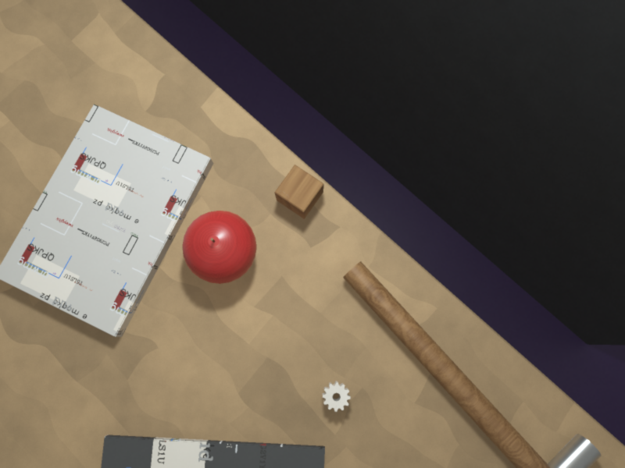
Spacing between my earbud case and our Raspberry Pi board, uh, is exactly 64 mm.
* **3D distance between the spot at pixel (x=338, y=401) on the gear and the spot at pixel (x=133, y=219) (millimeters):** 276
